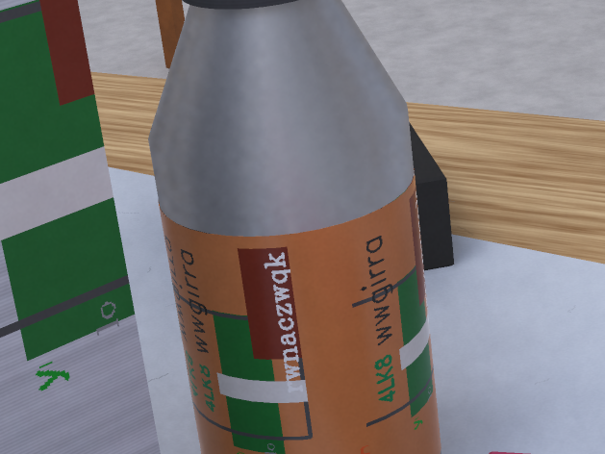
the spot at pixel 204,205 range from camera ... 11.5 in.
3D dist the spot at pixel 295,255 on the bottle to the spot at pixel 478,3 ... 151.1 in.
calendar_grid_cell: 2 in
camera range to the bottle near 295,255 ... 11.5 in.
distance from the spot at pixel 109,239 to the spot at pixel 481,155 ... 11.6 in.
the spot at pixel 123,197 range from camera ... 20.8 in.
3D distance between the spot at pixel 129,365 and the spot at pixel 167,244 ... 2.1 in.
